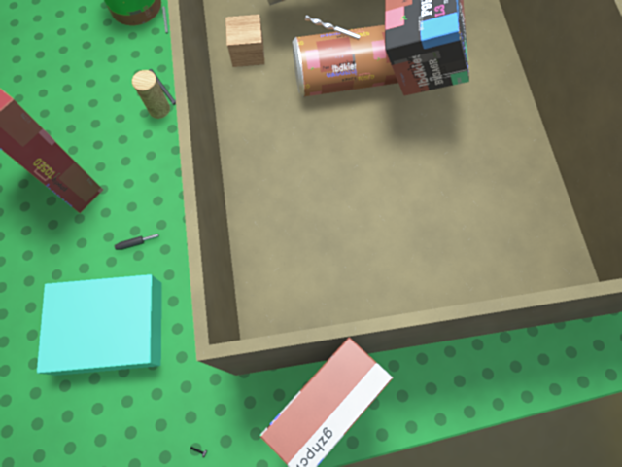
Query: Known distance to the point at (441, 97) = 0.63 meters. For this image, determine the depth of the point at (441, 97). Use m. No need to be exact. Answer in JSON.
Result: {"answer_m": 0.63}
